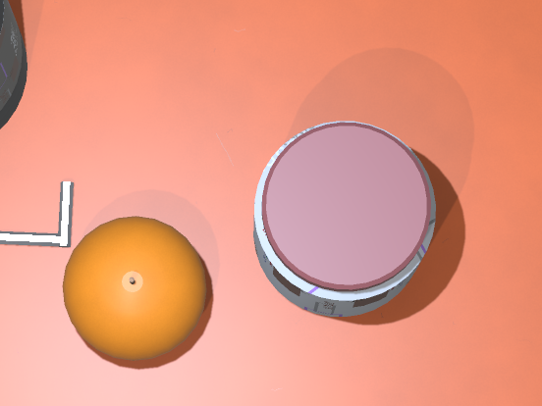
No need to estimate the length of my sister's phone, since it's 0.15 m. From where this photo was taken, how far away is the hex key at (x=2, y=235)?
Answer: 1.51 m
